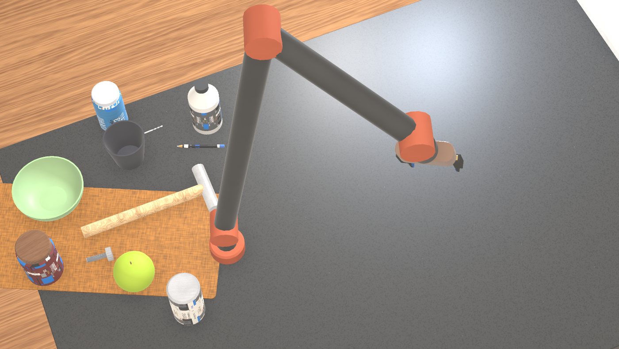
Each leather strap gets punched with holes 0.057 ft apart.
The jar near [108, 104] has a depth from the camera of 7 ft.
